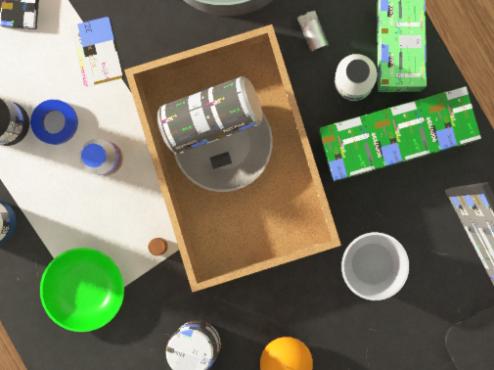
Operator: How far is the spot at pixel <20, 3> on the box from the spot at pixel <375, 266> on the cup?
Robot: Looks like 0.59m.
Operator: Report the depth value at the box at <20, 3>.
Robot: The camera is 1.76m from the box at <20, 3>.
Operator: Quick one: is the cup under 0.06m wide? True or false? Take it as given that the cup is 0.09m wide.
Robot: false
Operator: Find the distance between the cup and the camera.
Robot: The depth is 1.83m.
